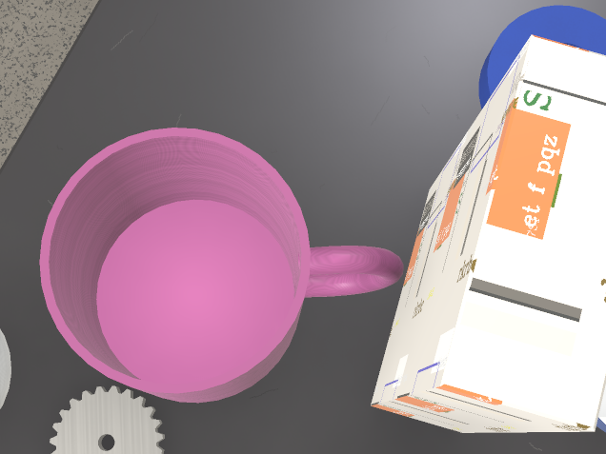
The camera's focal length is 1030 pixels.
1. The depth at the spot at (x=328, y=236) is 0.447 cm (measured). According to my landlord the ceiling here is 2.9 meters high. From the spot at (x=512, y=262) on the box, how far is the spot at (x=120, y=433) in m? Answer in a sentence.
That's roughly 0.214 meters.
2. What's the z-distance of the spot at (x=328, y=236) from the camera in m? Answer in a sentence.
Roughly 0.447 meters. The 0.447 cm figure must have the wrong number or unit.
